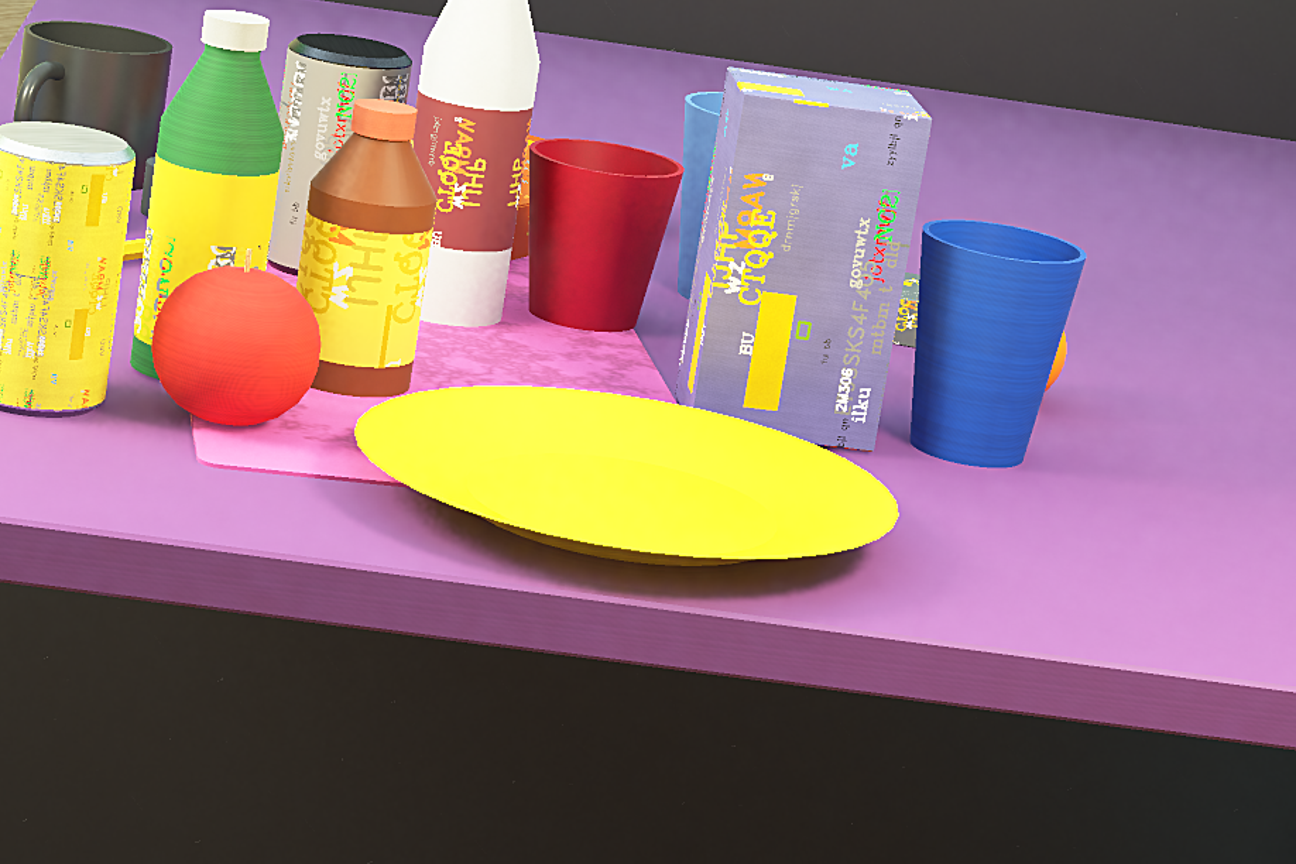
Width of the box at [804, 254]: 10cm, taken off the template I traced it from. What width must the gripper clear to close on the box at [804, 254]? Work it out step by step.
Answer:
Real size = 10.0 cm (as stated)
So the width is 10.0 cm.
